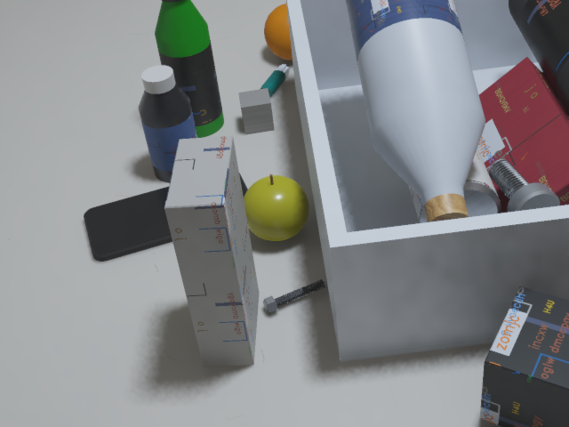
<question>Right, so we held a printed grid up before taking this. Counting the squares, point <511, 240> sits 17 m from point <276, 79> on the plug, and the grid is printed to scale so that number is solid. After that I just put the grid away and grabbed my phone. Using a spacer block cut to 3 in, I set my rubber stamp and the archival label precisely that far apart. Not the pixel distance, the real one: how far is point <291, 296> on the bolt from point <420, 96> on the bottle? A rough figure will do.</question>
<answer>Approximately 8 in.</answer>
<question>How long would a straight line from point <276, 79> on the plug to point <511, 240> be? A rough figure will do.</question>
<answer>Roughly 17 in. The 17 m figure must have the wrong number or unit.</answer>
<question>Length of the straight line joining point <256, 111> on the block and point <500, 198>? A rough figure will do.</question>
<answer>Approximately 11 in.</answer>
